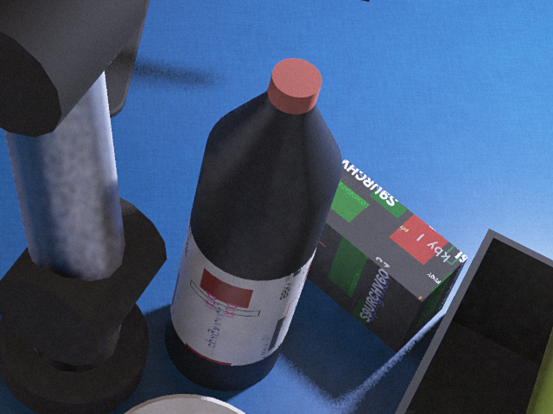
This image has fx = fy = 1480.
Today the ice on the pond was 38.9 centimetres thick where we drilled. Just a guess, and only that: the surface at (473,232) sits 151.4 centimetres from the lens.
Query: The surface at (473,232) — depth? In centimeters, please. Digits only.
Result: 122.3
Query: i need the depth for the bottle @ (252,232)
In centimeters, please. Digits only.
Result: 92.9
